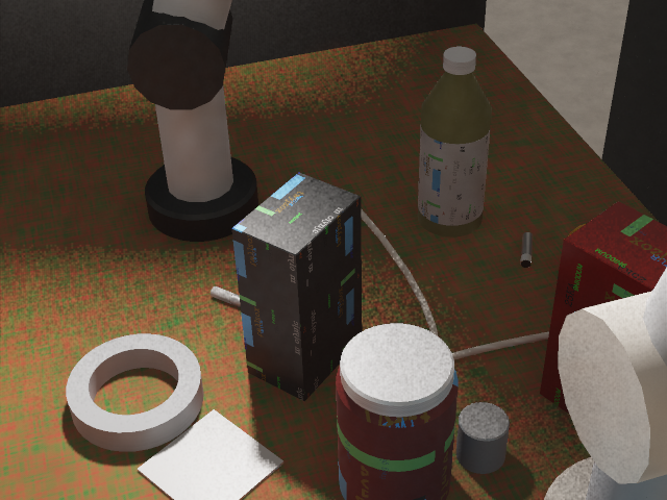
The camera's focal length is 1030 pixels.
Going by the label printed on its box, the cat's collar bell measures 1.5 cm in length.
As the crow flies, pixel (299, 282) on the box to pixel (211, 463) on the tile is 17 cm.
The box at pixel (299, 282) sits 79 cm from the camera.
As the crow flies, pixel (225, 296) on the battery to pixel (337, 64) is 46 cm.
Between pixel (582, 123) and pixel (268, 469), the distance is 178 cm.
